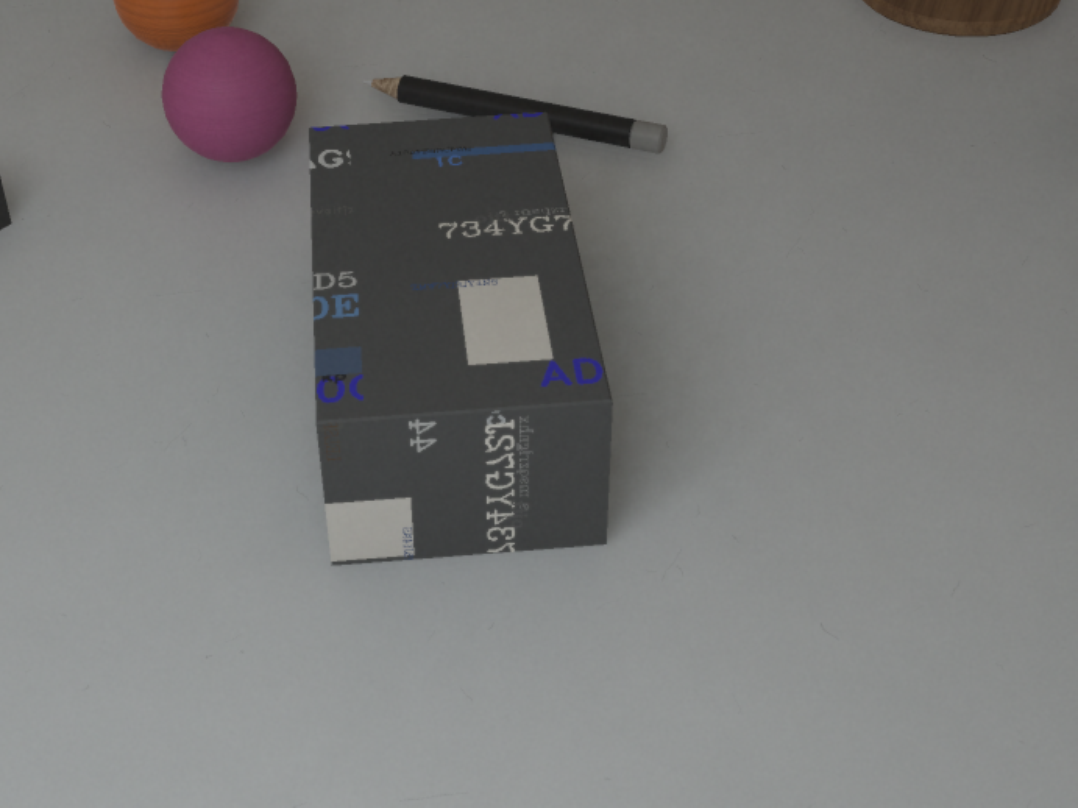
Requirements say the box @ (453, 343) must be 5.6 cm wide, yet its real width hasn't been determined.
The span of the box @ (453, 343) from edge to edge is 9.1 cm.
